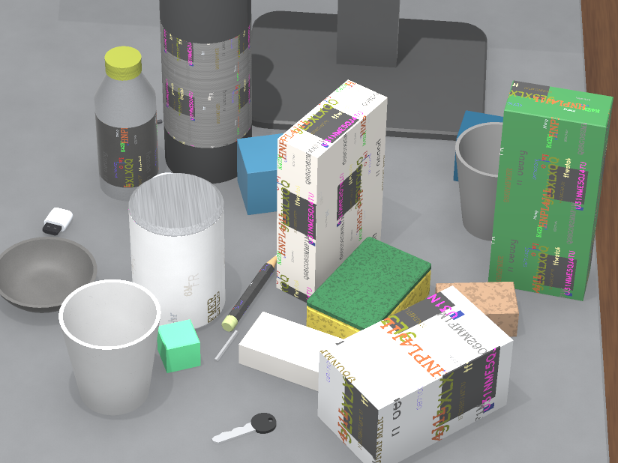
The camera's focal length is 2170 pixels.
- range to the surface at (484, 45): 2.01 m
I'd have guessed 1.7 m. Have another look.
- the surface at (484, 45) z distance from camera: 2.01 m
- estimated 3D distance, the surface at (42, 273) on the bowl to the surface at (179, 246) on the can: 0.16 m
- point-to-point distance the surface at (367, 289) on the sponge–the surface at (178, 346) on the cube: 0.16 m
